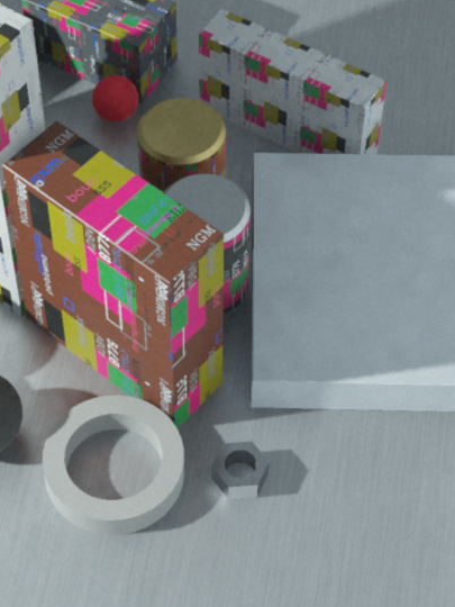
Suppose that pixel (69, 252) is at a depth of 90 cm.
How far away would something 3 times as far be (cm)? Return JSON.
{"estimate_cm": 270}
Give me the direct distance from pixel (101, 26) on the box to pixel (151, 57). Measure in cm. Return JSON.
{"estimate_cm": 4.2}
